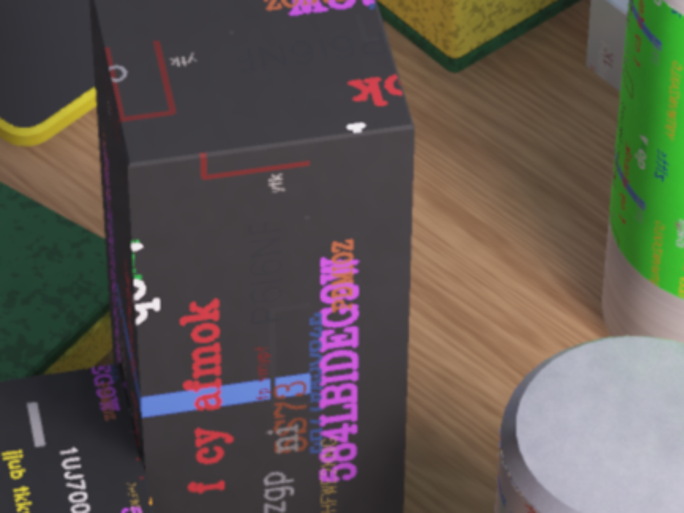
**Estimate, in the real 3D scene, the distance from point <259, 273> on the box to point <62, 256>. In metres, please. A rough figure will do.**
approx. 0.18 m

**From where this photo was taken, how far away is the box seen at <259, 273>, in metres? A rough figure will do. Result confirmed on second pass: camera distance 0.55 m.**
0.55 m

